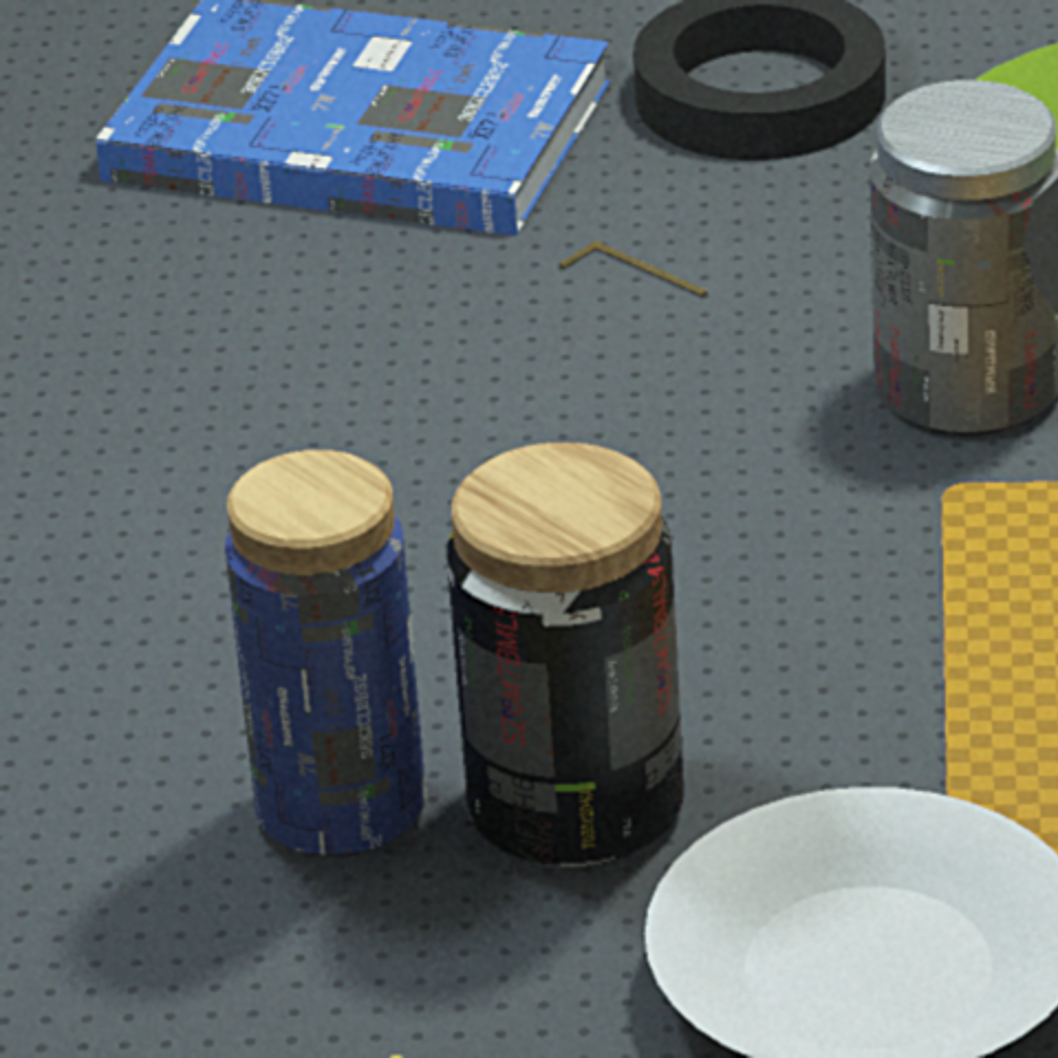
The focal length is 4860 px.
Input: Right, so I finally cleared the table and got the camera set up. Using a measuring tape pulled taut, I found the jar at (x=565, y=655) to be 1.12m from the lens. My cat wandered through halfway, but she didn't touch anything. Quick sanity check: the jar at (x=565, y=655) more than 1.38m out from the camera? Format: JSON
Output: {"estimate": false}
